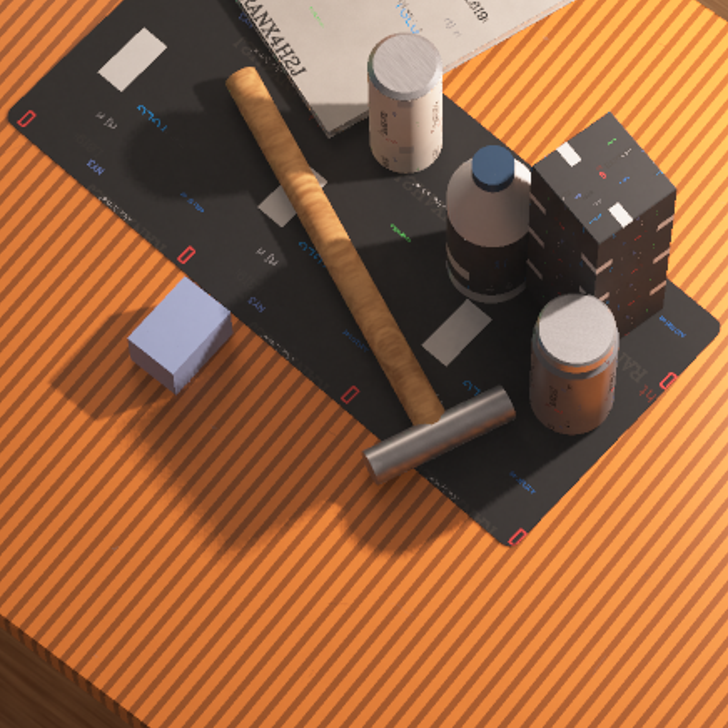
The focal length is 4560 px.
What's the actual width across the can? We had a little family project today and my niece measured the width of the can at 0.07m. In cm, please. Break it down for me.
Physical size ≈ 7.0 cm (from the question)
No estimate is needed, so the answer is 7.0 cm.
